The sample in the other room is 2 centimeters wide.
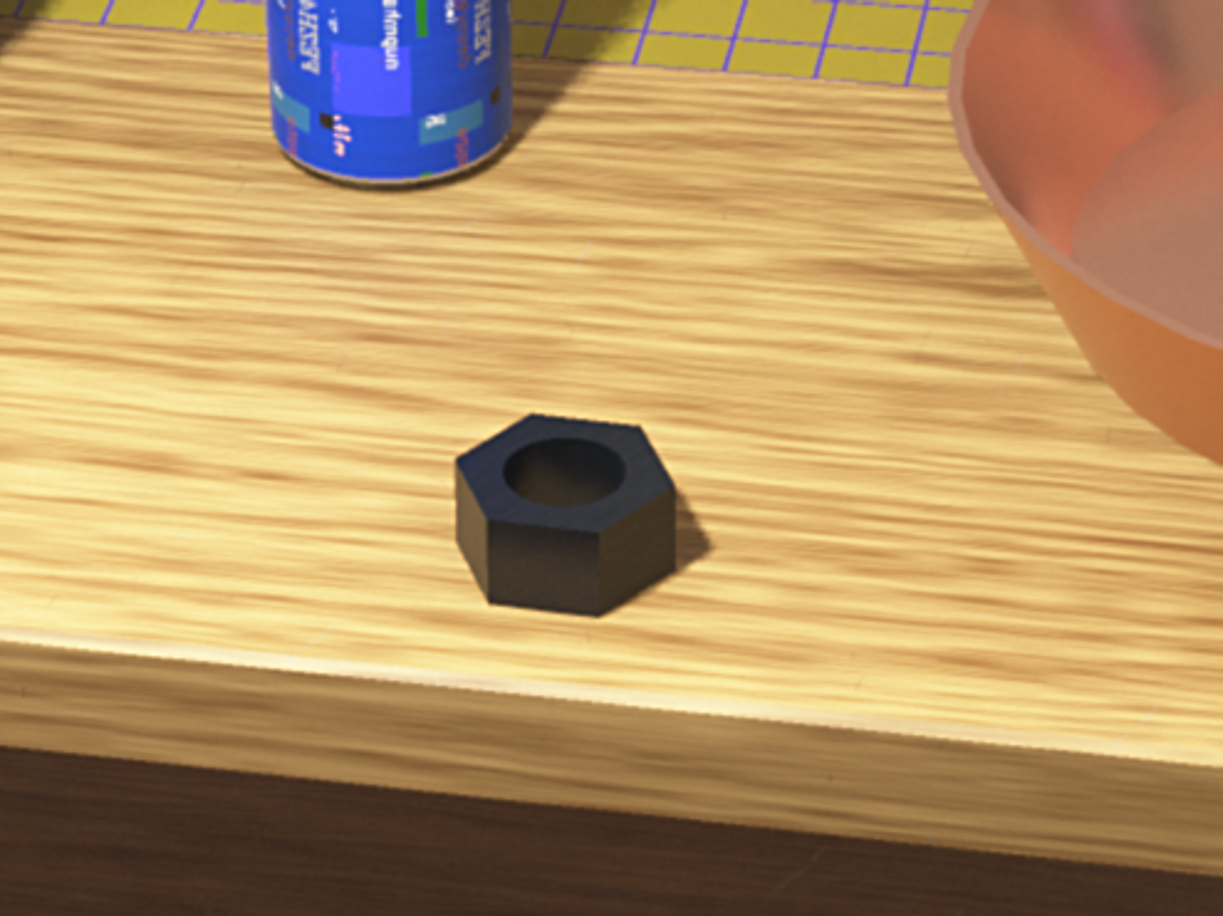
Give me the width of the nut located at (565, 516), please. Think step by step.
Depth ≈ 112.9 cm
Opposite edges: (456, 516), (674, 516)
Size in pixels = 674 - 456 = 218 px
Focal length ≈ 5790 px
Real size = depth * size in pixels / focal length = 112.9 * 218 / 5790 = 4.3 cm
